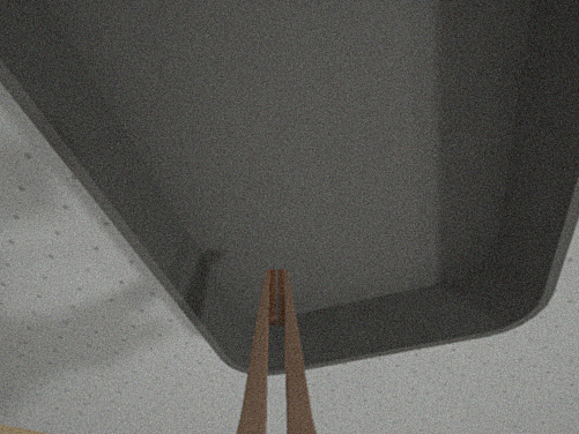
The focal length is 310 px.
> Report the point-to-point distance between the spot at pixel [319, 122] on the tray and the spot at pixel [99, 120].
8.8 cm
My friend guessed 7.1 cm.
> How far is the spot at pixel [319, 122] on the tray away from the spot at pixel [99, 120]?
8.8 cm
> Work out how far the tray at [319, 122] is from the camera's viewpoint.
13.9 cm
